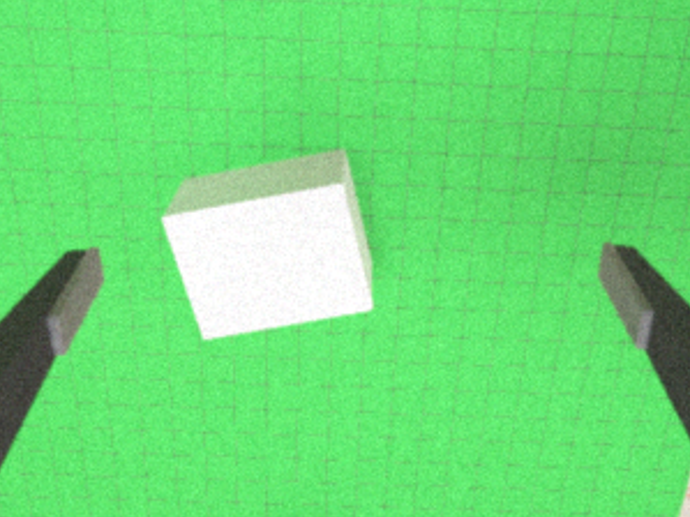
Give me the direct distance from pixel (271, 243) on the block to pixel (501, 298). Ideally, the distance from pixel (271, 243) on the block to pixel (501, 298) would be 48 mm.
100 mm

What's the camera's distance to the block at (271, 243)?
260 mm

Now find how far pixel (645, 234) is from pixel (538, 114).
66 mm

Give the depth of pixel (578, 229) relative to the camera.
290 mm

